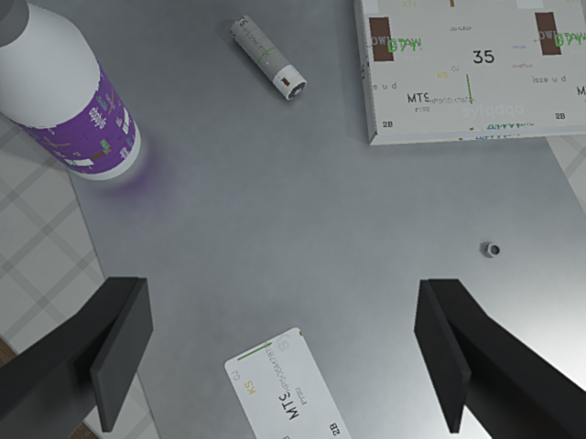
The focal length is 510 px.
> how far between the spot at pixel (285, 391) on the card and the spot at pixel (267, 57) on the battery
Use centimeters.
22.7 centimeters
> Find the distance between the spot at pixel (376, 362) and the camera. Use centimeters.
34 centimeters
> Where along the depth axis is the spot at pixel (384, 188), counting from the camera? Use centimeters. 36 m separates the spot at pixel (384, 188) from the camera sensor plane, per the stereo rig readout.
36 m can't be right. It looks like about 36.5 centimeters.
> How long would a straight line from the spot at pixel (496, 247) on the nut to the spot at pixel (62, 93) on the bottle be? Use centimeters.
28.8 centimeters
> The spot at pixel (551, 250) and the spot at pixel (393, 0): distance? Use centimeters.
21.2 centimeters
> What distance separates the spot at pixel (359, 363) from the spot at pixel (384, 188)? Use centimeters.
12.2 centimeters
